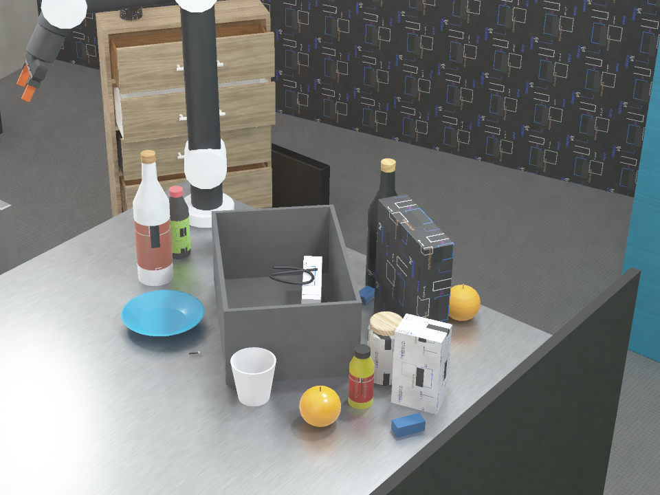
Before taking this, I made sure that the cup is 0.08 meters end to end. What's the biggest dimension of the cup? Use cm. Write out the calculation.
Physical size = 8.0 cm, as given
Answer: 8.0 cm
